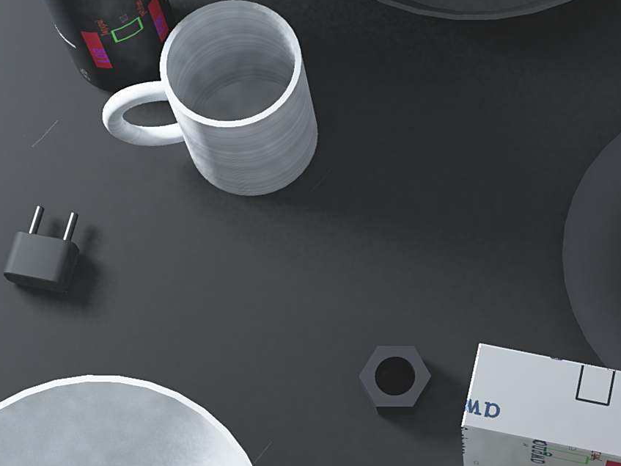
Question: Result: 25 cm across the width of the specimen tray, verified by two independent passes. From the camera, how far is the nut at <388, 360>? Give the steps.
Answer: Physical span ≈ 3.6 cm
Edges: (360, 380), (431, 380)
Span in pixels = 431 - 360 = 71 px
Focal length ≈ 1750 px
Distance = focal length × physical span / span in pixels = 1750 × 3.6 / 71 = 88.7 cm
